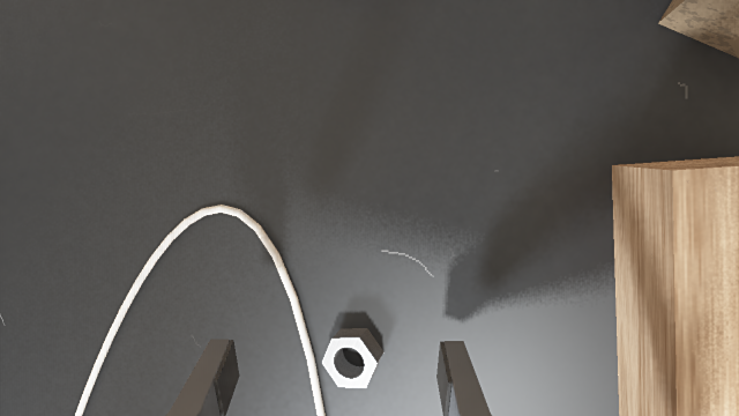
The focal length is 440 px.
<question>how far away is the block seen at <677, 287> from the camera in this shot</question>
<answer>9.3 centimetres.</answer>
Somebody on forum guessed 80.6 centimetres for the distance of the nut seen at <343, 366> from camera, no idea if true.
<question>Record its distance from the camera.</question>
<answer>17.3 centimetres.</answer>
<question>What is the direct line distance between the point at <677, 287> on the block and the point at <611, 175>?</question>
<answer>5.8 centimetres.</answer>
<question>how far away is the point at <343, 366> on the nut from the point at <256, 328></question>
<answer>4.2 centimetres.</answer>
